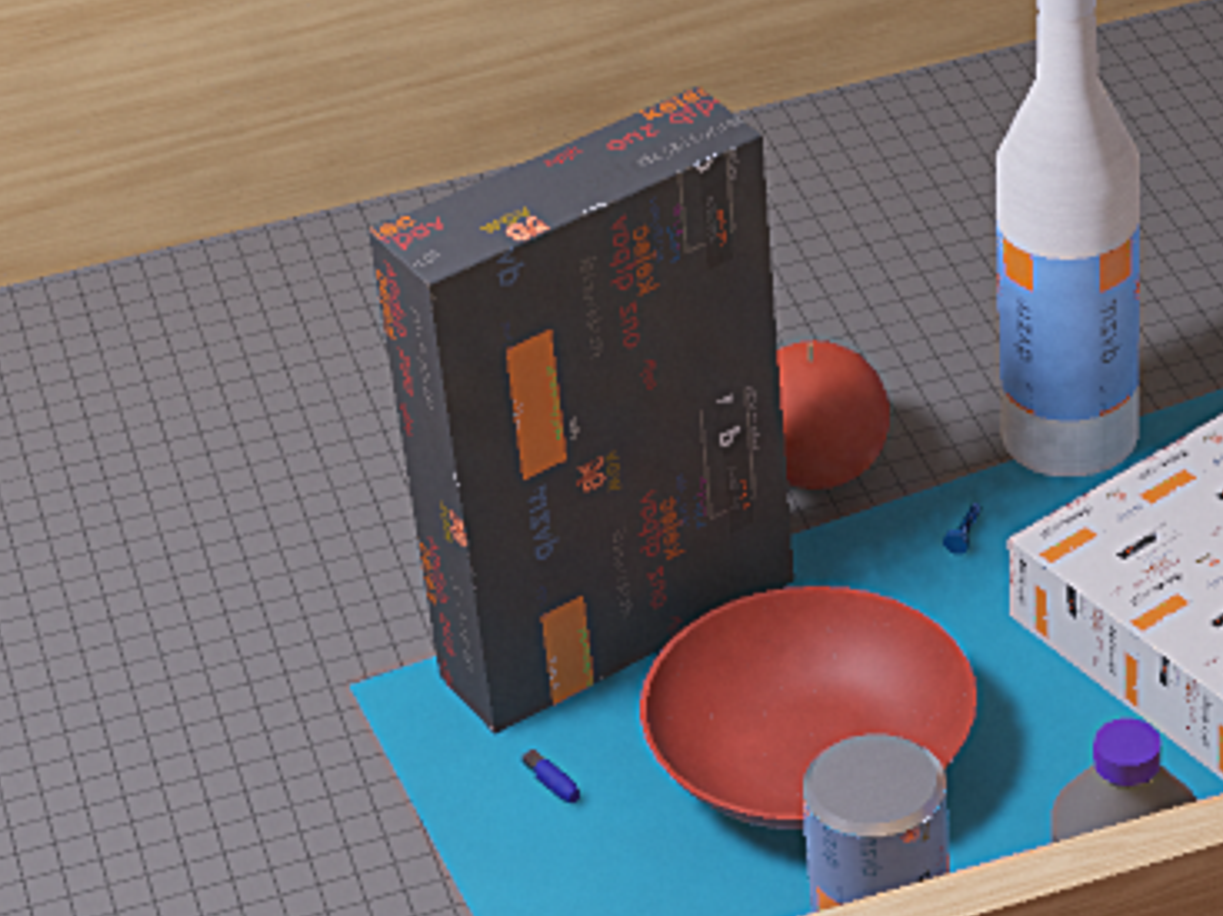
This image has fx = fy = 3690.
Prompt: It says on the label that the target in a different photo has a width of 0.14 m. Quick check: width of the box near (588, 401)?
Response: around 0.2 m

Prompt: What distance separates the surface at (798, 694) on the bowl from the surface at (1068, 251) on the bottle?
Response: around 0.27 m

